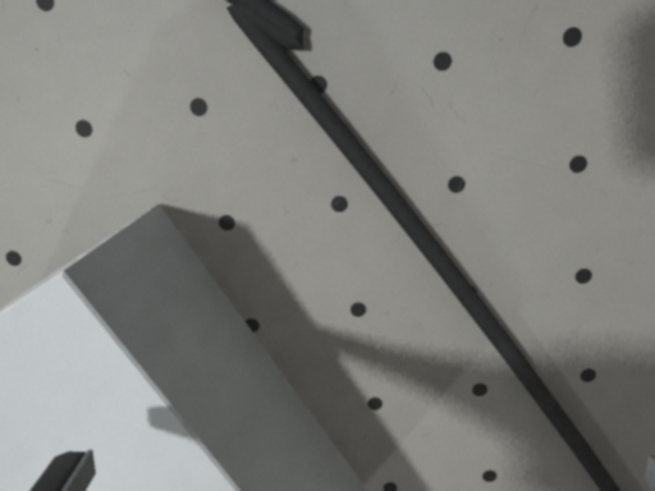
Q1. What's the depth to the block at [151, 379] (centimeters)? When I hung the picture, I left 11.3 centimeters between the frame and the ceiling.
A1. 11.7 centimeters

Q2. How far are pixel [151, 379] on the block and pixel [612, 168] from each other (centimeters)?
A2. 13.3 centimeters

